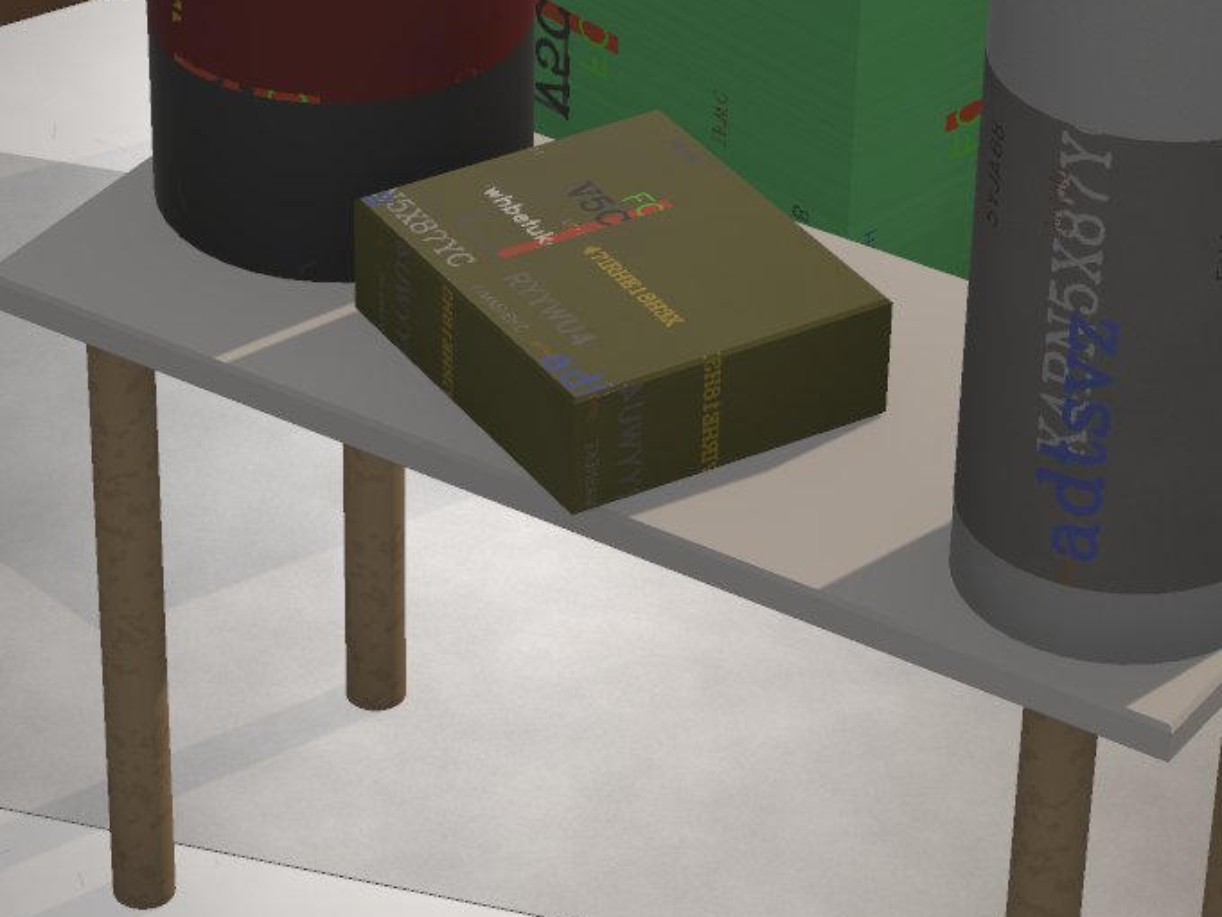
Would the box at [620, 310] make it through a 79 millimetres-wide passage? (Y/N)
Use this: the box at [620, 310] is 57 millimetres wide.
Y.

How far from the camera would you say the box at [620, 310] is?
685 millimetres.

